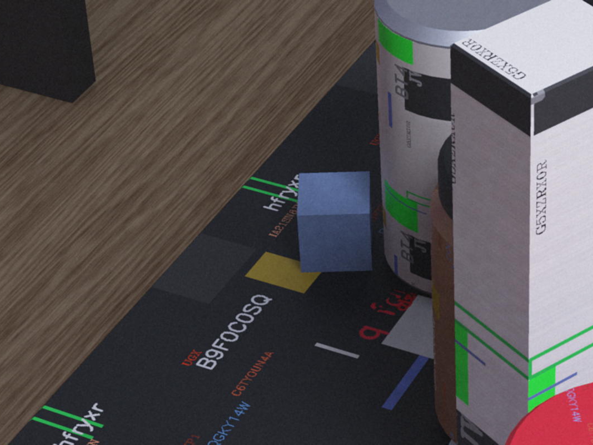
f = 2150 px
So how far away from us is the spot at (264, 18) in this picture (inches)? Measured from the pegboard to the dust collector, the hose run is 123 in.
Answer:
The depth of the spot at (264, 18) is 103 in.
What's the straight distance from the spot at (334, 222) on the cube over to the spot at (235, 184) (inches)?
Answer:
A string stretched from the spot at (334, 222) on the cube to the spot at (235, 184) would measure 60 in.
